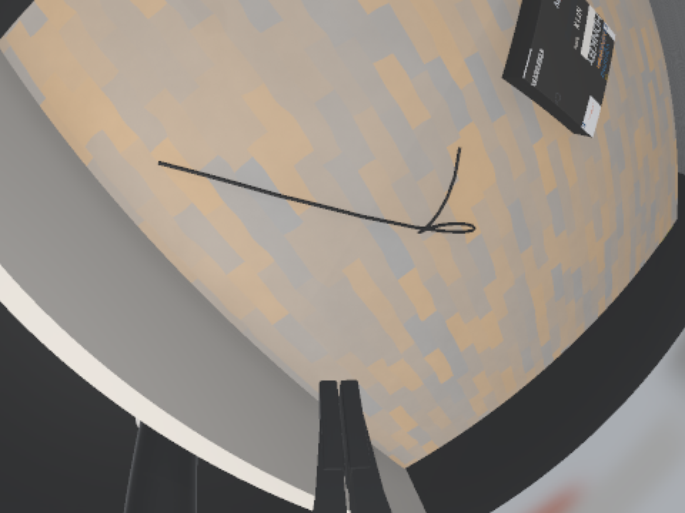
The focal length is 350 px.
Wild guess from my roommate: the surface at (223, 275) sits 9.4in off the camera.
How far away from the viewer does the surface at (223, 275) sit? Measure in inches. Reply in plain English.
12.7in, roughly.
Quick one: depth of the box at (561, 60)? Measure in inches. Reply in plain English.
Maybe 11.5in.
